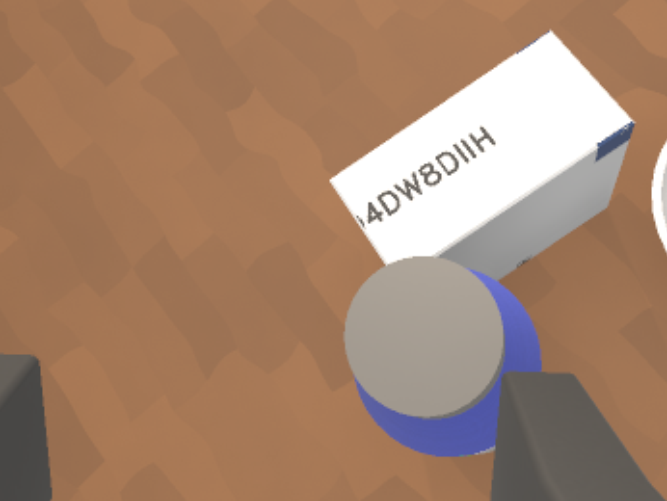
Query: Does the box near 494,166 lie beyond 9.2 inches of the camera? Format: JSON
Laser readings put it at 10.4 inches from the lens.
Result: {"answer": true}
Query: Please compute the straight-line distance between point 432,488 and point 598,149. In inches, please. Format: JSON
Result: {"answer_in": 6.5}
